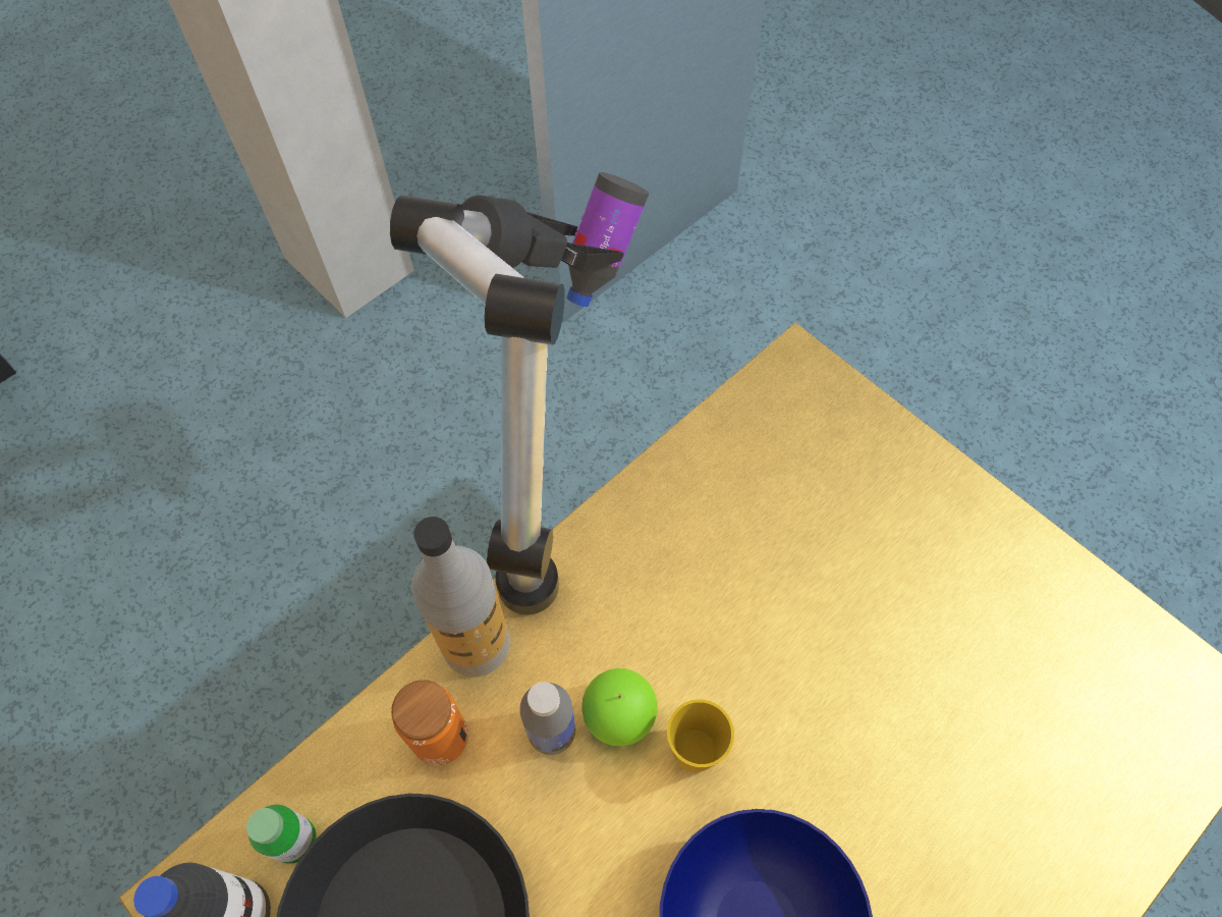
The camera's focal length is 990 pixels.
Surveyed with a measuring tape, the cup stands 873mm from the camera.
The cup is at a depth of 873mm.
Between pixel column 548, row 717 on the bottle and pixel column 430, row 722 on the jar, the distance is 93mm.
